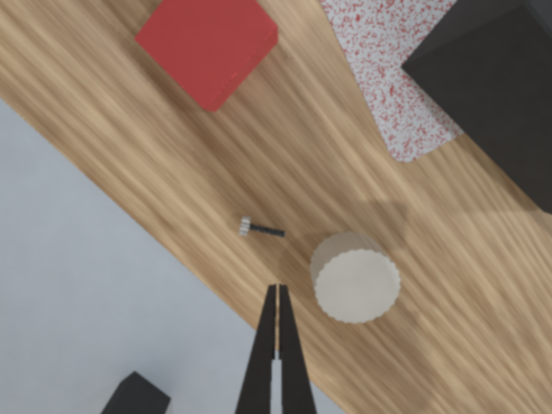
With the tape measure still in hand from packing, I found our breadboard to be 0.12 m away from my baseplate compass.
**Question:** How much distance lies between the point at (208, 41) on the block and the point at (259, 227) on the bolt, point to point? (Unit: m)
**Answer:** Somewhere around 0.117 m.

